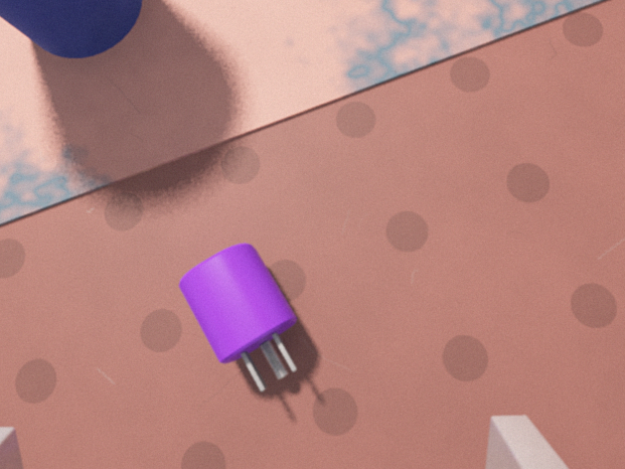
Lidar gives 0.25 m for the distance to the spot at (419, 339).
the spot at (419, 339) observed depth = 0.25 m
